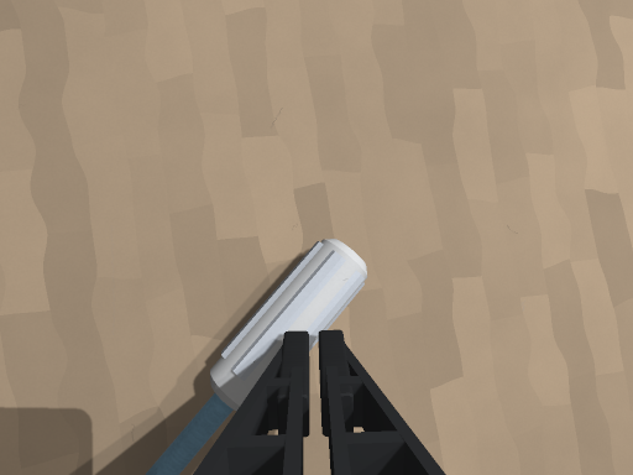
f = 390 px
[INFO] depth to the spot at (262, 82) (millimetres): 160
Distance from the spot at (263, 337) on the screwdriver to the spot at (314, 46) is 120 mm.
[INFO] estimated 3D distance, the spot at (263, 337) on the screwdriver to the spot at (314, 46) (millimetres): 120
